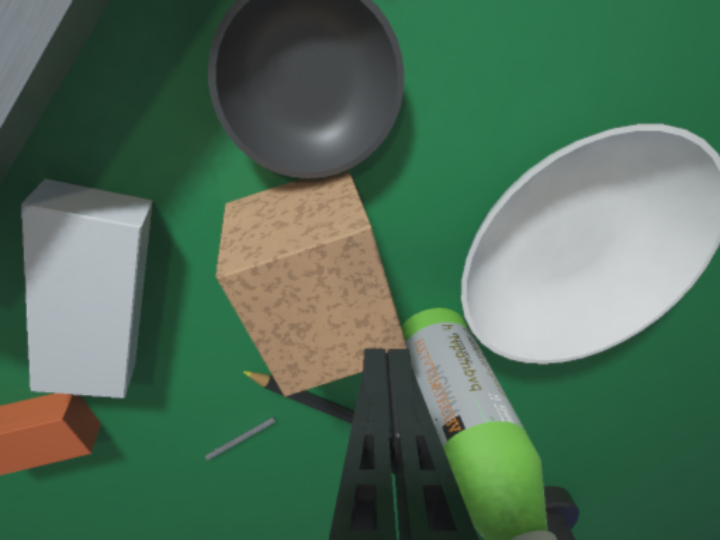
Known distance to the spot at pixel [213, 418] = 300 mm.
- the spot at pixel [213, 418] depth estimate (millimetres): 300
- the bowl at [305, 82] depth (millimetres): 192
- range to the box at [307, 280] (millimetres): 177
